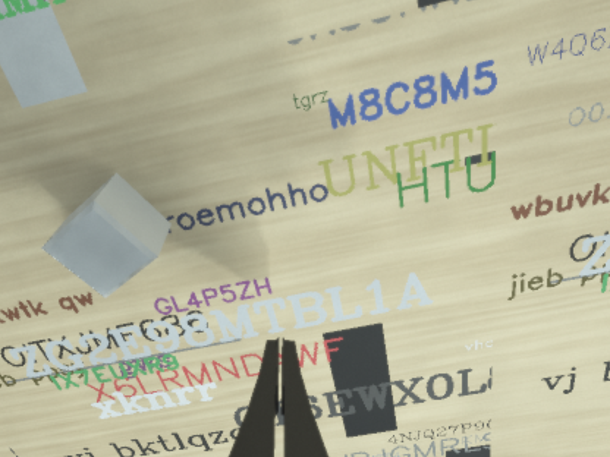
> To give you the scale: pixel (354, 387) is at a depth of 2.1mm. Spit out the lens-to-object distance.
It looks closer to 181mm, so I'd double-check that 2.1mm.
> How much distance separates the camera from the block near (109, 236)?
about 117mm
